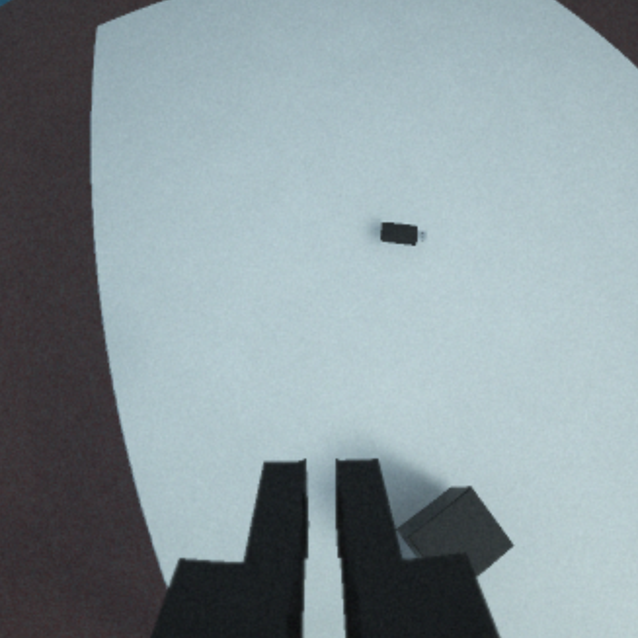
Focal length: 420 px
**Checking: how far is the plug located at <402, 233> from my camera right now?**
The plug located at <402, 233> sits about 28.2 centimetres away.

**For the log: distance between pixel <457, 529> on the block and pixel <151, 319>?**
About 22.8 centimetres apart.

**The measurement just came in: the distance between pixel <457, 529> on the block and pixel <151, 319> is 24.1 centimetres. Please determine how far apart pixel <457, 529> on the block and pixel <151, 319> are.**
I get 24.1 centimetres.

